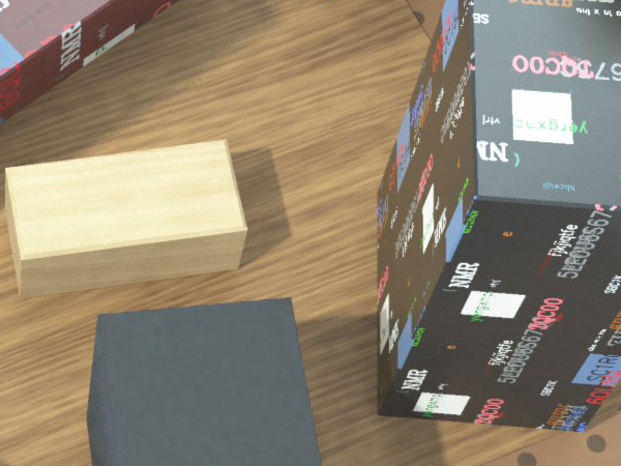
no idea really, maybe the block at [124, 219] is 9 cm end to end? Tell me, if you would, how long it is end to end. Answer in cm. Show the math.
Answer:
Depth ≈ 58.8 cm
Endpoints: (9, 233), (240, 202)
Apparent size = √((240 - 9)² + (233 - 202)²) = 233 px
Focal length ≈ 2030 px
Real size = depth × apparent size / focal length = 58.8 × 233 / 2030 = 6.7 cm
